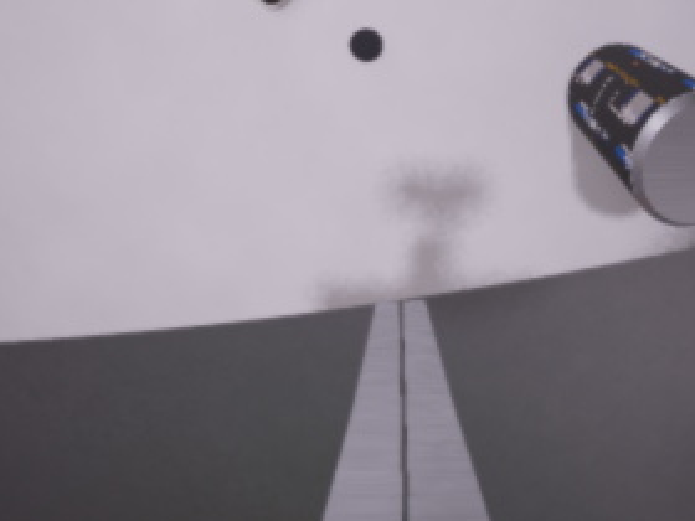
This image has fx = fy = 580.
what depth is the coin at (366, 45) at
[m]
around 0.323 m

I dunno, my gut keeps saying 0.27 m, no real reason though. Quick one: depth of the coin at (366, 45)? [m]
around 0.323 m

